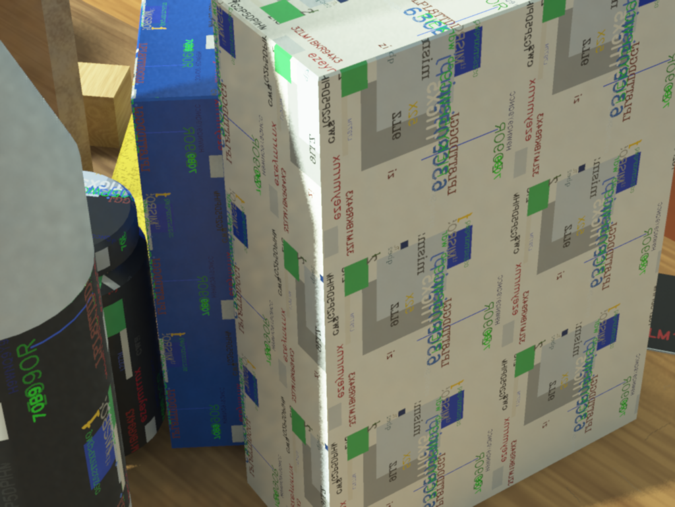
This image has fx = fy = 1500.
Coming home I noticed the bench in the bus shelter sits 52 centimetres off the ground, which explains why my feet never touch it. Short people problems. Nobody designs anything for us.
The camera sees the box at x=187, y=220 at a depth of 54 centimetres.
